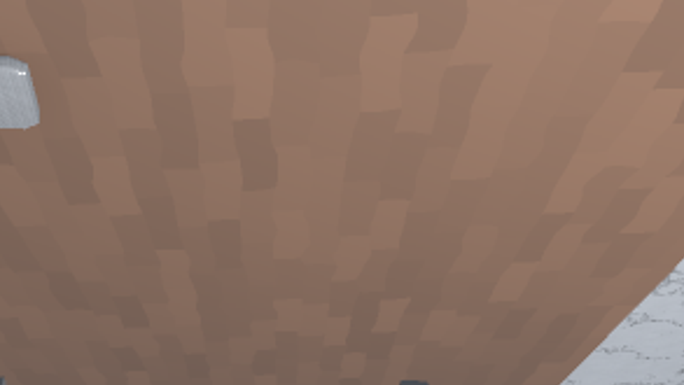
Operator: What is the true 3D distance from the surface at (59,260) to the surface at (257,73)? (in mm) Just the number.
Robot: 188
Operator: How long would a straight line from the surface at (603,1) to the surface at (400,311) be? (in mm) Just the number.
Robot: 273
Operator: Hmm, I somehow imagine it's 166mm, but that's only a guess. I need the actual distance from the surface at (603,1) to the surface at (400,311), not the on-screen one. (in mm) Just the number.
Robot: 273
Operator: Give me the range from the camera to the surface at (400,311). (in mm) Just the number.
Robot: 531
